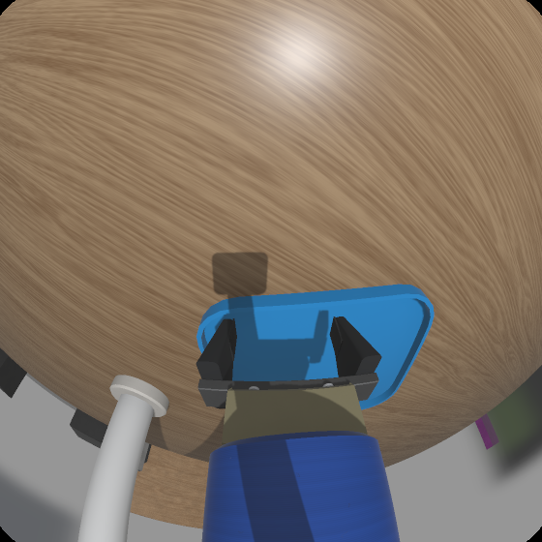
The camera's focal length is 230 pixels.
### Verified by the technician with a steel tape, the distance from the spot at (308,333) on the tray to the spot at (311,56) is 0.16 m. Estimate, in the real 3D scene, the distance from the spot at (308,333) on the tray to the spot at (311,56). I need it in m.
0.16 m

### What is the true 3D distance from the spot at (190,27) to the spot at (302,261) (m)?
0.14 m

